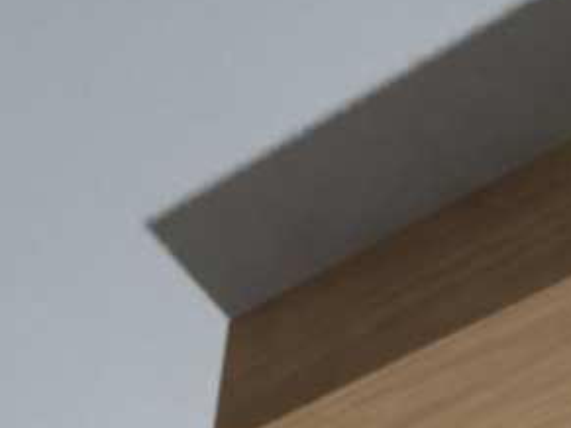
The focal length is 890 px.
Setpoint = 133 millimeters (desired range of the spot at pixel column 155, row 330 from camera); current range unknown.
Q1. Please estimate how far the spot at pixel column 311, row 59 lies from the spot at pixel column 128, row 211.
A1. 56 millimeters

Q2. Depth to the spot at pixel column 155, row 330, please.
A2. 226 millimeters

